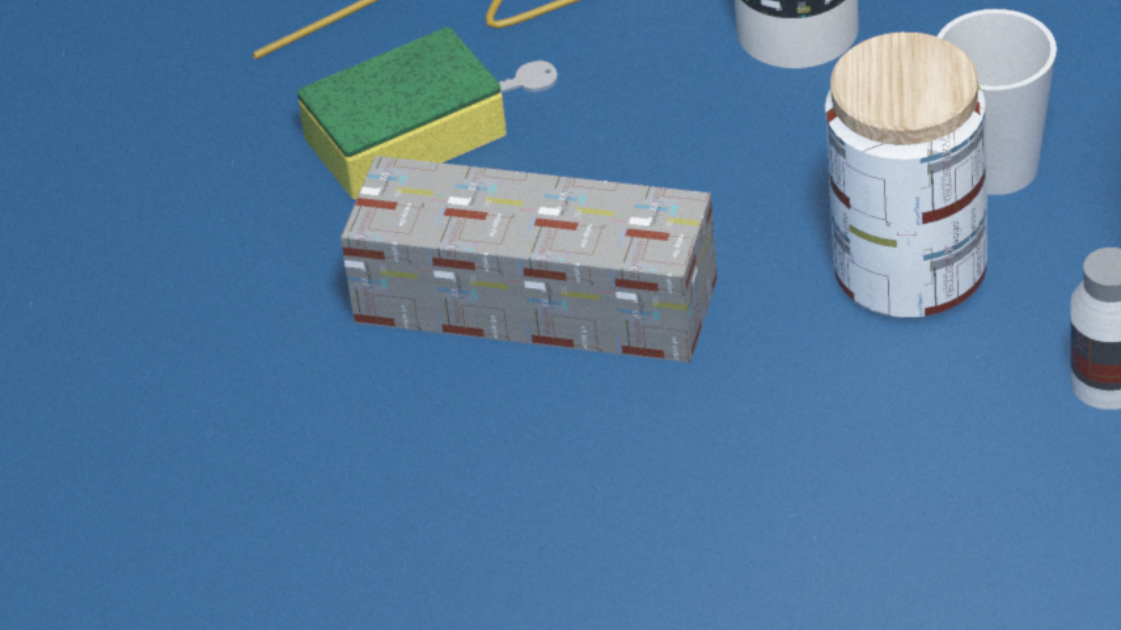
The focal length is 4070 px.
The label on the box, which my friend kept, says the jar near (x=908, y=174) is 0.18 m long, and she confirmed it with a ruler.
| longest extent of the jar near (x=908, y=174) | 0.18 m |
